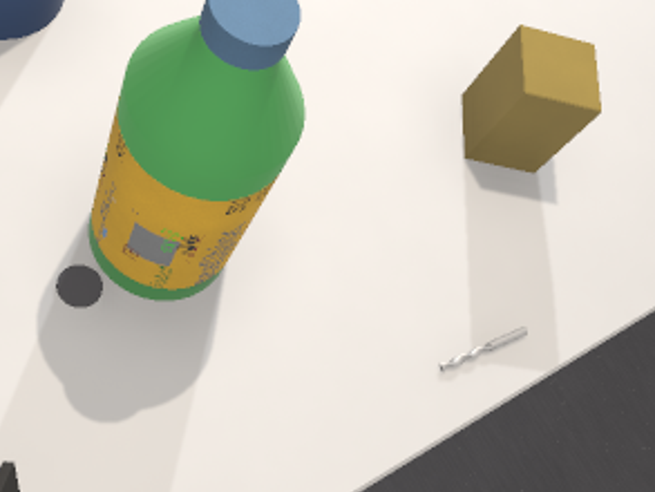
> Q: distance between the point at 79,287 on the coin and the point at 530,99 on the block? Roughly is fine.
Roughly 24 centimetres
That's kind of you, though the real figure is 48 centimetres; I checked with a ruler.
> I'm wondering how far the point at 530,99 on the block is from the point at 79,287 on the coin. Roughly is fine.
48 centimetres
